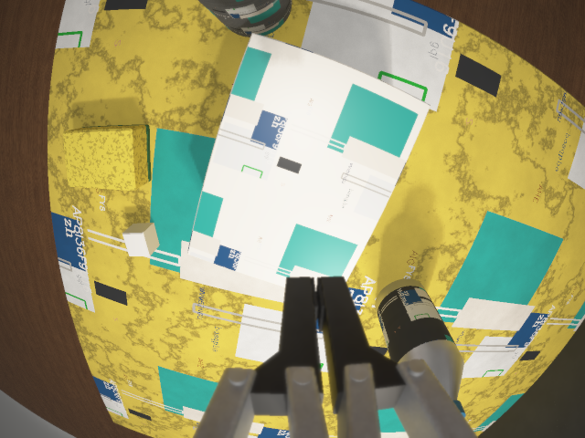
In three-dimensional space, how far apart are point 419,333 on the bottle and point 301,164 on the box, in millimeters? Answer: Looks like 188mm.
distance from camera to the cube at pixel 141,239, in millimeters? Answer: The camera is 279mm from the cube at pixel 141,239.
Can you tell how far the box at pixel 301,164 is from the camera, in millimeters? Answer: About 188mm from the camera.
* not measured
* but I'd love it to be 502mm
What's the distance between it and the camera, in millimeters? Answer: Its depth is about 188mm.
